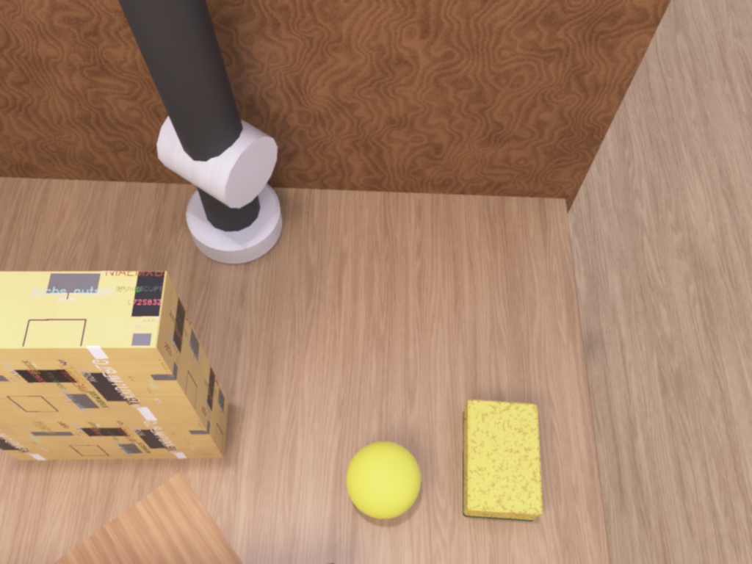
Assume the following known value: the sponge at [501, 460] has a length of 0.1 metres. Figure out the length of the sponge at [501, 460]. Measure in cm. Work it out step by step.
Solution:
True size ≈ 10.0 cm (given)
No estimate is needed, so the answer is 10.0 cm.
